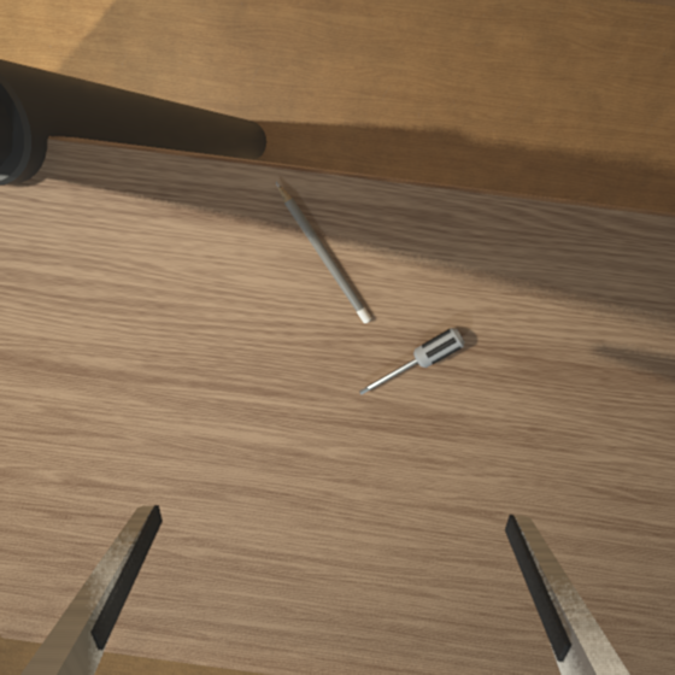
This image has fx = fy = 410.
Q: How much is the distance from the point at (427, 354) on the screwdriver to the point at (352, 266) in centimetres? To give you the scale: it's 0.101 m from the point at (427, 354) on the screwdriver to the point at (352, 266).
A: I get 10.1 cm.
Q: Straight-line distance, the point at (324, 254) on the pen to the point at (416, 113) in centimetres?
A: 82.4 cm
